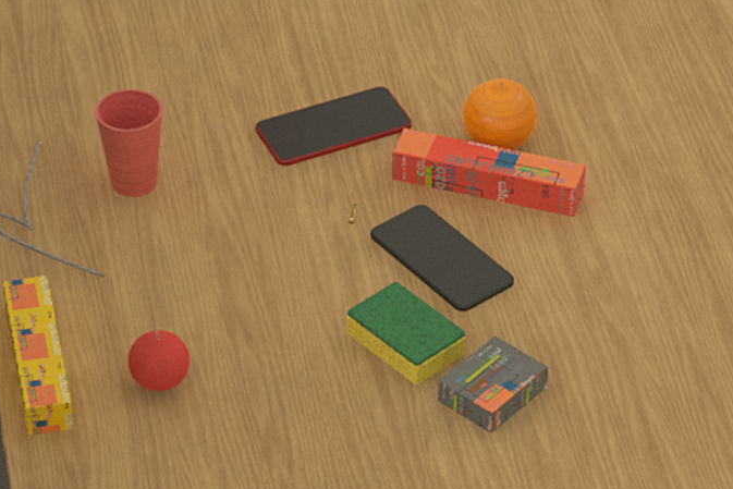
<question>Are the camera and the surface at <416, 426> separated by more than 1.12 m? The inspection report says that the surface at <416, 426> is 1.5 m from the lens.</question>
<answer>Yes</answer>
